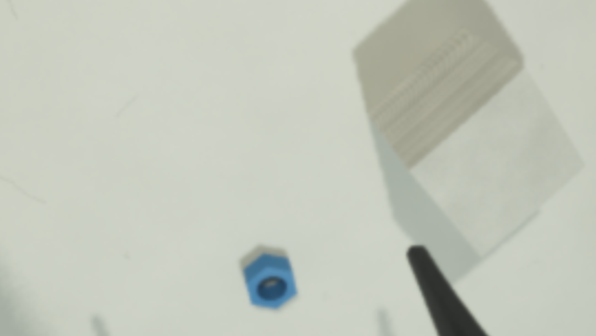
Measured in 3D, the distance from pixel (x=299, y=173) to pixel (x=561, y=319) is 173 millimetres.
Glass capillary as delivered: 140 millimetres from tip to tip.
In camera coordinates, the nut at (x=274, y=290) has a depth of 273 millimetres.
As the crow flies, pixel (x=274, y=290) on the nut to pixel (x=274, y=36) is 106 millimetres.
